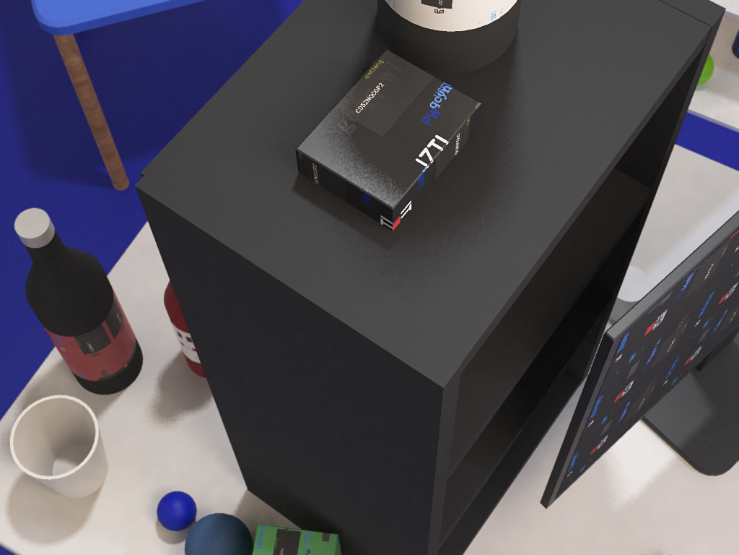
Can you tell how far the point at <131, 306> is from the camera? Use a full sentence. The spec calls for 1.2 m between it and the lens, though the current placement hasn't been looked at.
The point at <131, 306> has a depth from the camera of 1.303 m.
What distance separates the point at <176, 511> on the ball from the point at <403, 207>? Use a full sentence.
The direct distance between the point at <176, 511> on the ball and the point at <403, 207> works out to 0.605 m.
